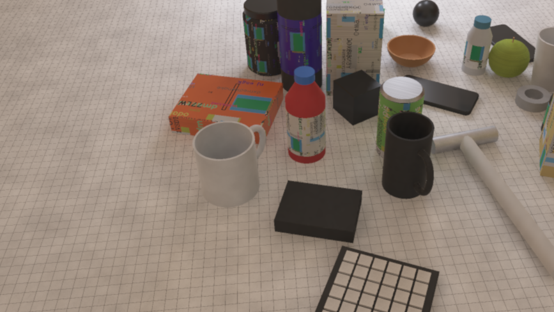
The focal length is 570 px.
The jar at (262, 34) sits 102.6 cm from the camera.
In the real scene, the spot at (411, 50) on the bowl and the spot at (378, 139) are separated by 32.1 cm, point to point.
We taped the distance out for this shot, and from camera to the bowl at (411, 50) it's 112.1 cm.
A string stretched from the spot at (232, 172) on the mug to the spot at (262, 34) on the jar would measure 33.6 cm.
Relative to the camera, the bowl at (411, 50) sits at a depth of 112.1 cm.
